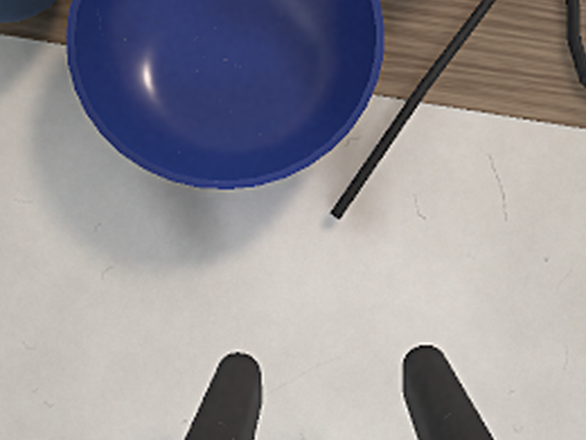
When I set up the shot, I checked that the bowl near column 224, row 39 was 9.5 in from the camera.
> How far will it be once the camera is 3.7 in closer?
5.8 in
